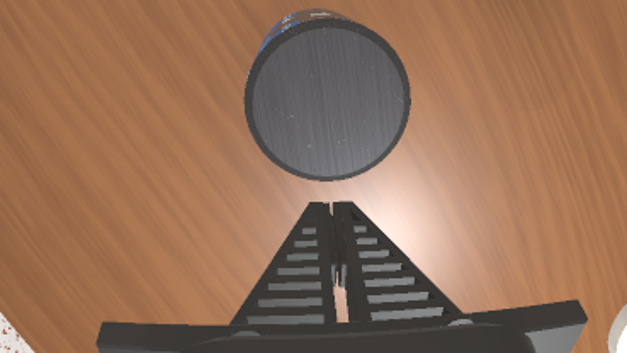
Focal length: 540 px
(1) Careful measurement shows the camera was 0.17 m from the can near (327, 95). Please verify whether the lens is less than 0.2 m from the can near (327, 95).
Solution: Yes.
